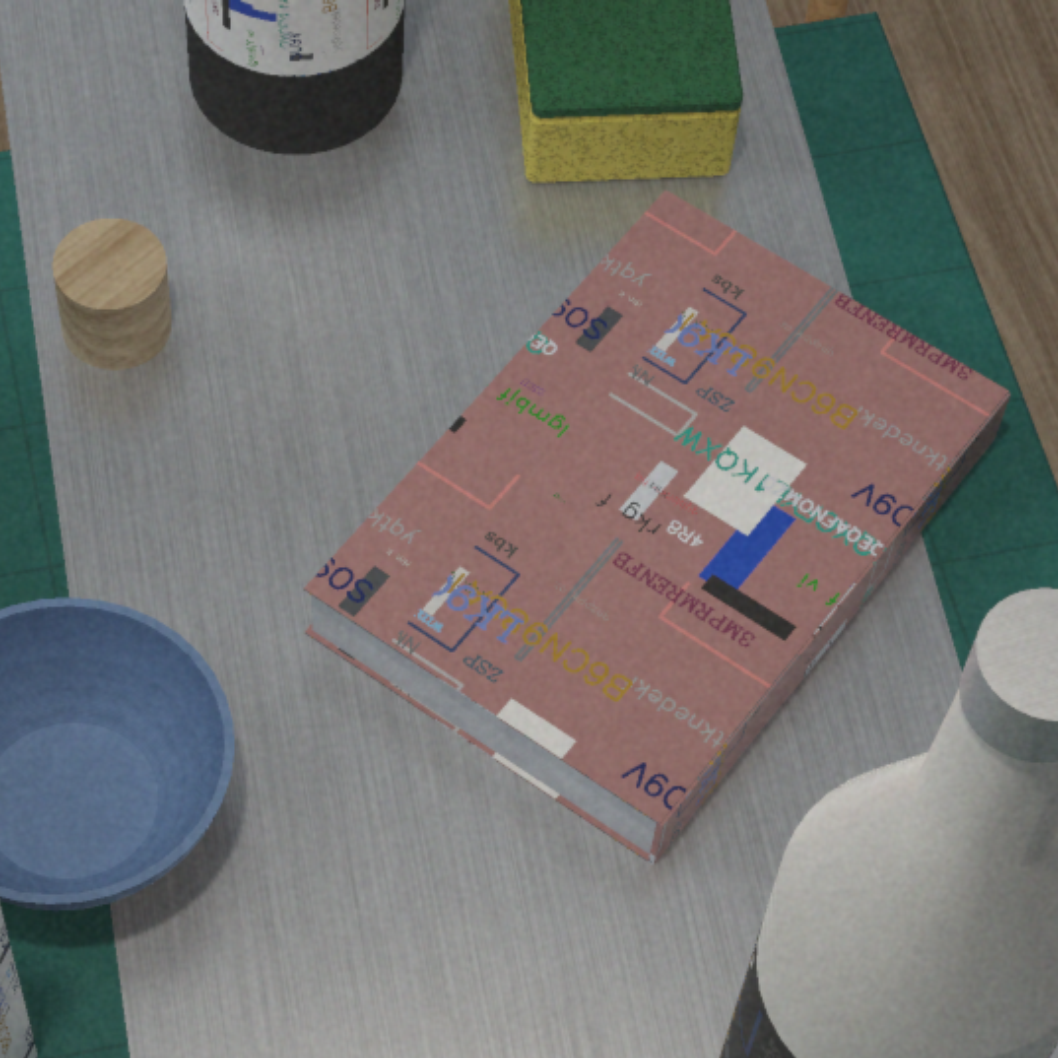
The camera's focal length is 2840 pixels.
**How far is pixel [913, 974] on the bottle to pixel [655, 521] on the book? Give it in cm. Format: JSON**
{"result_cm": 29.7}

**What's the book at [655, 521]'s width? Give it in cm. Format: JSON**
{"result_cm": 14}

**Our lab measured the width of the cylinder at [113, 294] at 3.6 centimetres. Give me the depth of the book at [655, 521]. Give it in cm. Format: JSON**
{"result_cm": 89.4}

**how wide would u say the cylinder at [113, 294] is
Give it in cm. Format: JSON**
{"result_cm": 3.6}

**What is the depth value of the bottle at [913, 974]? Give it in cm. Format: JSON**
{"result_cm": 62.8}

